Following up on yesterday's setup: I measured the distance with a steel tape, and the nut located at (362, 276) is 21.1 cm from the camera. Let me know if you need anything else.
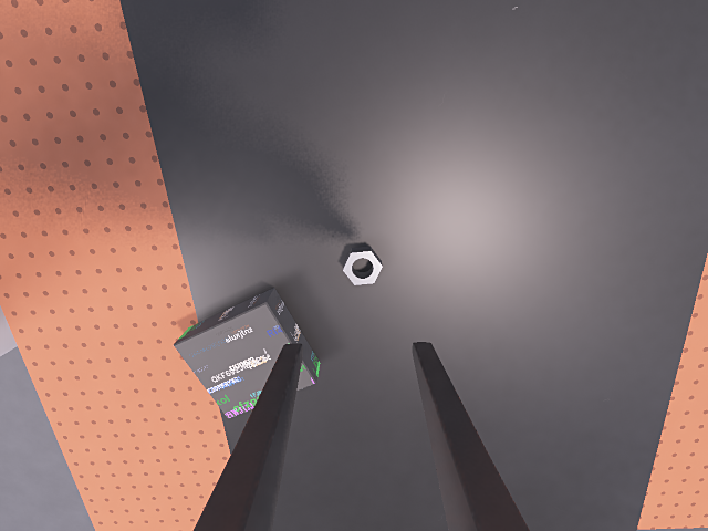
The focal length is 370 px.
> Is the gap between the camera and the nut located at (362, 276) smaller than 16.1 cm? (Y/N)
N
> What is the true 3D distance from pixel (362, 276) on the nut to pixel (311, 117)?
8.9 cm
